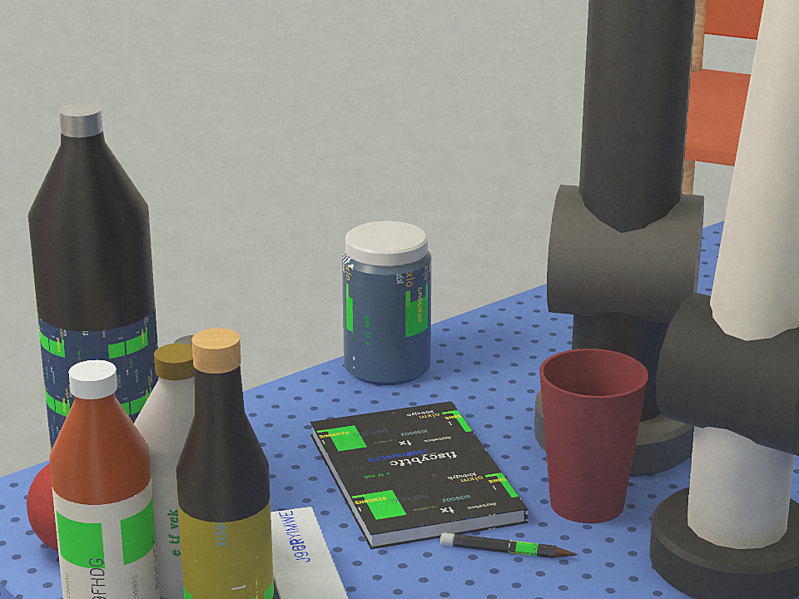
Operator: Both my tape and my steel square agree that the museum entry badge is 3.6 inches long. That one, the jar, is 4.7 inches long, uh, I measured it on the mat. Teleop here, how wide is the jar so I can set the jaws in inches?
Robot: 2.5
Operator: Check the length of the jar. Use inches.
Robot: 4.7
